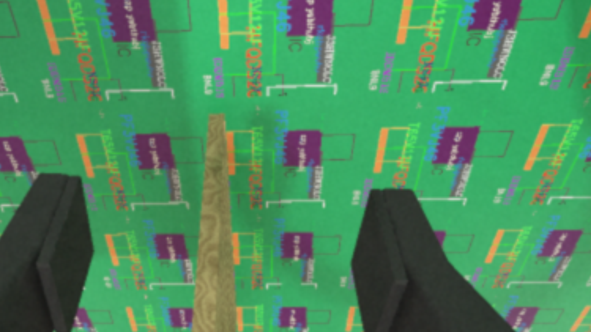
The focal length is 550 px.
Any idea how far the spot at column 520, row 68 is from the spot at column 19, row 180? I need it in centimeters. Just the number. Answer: 123.3
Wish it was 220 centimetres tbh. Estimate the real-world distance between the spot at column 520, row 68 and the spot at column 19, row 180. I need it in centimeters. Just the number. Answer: 123.3
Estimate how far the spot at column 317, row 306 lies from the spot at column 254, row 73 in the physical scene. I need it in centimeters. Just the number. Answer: 91.3
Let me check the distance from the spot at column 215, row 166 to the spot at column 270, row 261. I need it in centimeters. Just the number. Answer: 60.1
